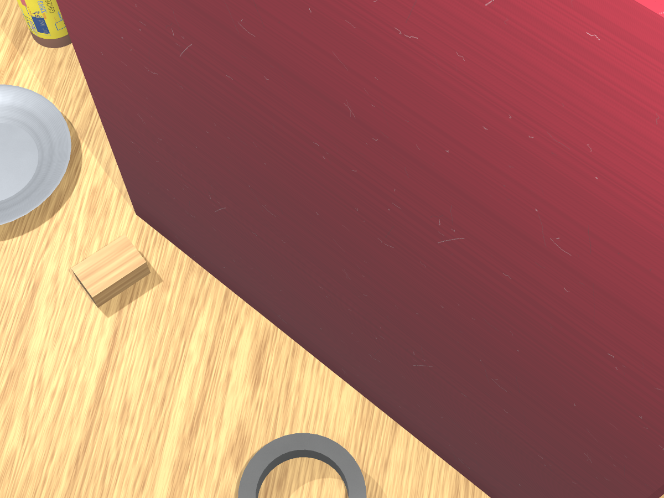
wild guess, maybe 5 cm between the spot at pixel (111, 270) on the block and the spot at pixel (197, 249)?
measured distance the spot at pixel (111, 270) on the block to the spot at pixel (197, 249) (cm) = 8
